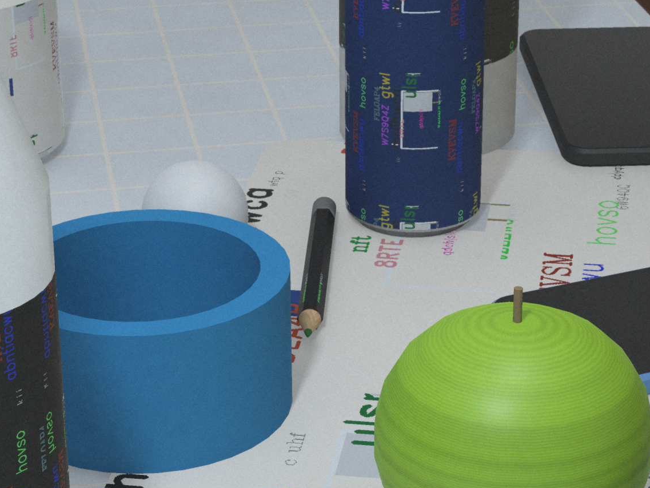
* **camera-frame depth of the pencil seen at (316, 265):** 0.781 meters.
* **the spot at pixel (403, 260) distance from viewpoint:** 0.805 meters.
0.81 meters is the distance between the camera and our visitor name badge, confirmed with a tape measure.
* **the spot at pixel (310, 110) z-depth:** 0.953 meters.
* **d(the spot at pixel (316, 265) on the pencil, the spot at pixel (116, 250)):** 0.088 meters.
